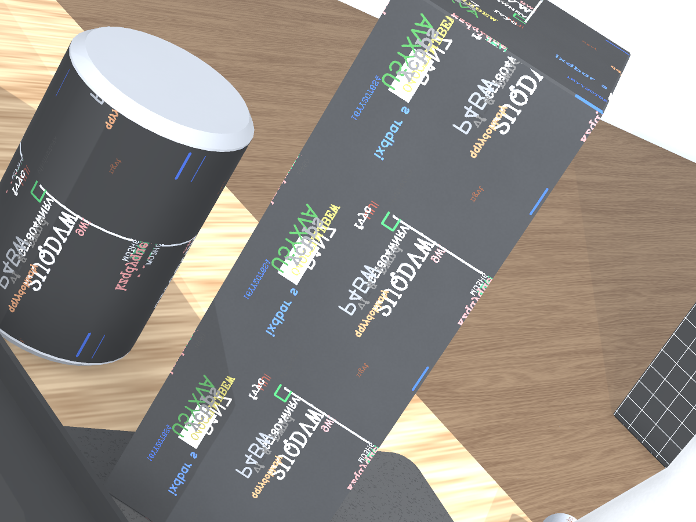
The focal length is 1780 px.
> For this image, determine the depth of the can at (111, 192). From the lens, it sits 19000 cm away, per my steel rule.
19000 cm can't be right. It looks like about 62.8 cm.
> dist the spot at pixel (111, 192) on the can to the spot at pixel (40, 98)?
22.5 cm.
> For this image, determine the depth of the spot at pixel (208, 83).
66.2 cm.
